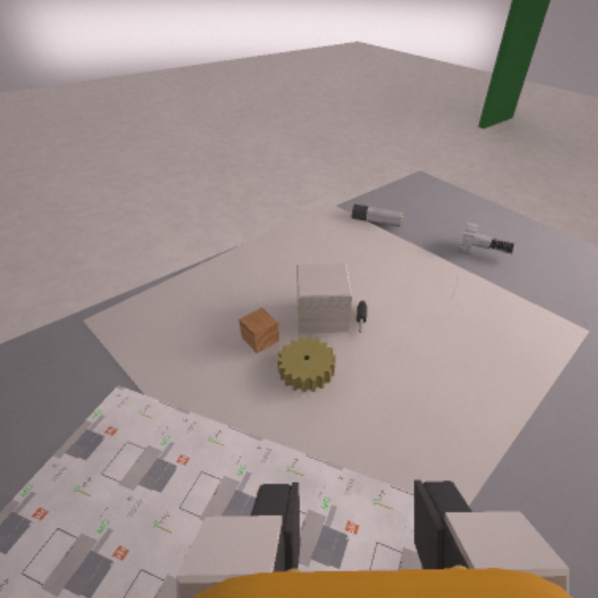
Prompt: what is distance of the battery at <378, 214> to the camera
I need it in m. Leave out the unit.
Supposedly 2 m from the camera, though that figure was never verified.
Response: 0.559

